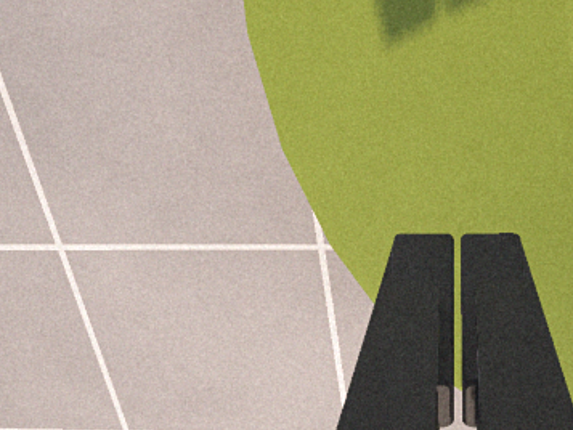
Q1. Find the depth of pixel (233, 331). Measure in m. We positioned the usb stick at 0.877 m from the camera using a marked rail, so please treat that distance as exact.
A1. 0.18

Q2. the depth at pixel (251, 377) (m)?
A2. 0.188

